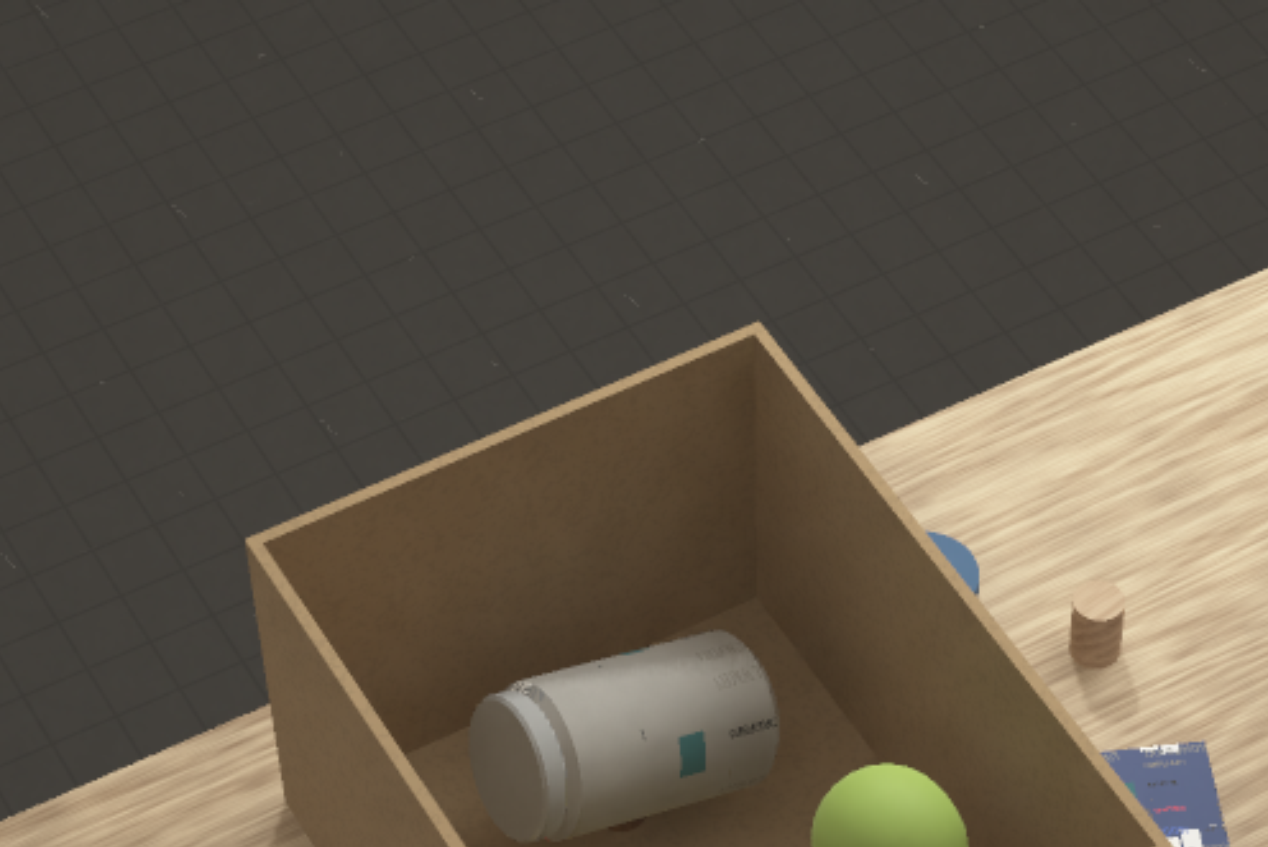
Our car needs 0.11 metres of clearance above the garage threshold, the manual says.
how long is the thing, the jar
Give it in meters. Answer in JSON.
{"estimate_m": 0.16}

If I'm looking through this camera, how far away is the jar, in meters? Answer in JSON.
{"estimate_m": 2.24}

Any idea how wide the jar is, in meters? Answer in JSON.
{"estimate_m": 0.08}

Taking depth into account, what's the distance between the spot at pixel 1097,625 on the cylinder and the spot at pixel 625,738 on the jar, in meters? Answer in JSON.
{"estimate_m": 0.3}

